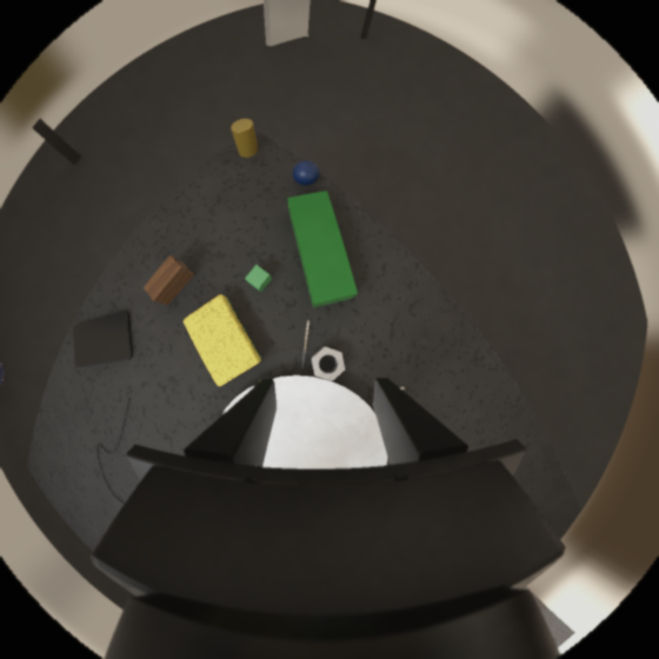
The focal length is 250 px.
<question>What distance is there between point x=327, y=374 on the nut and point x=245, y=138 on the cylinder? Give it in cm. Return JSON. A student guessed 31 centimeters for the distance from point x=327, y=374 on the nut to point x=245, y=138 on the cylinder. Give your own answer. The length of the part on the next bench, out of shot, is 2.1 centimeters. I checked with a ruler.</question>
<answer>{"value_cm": 37.1}</answer>
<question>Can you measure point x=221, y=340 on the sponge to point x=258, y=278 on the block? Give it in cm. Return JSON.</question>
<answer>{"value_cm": 9.2}</answer>
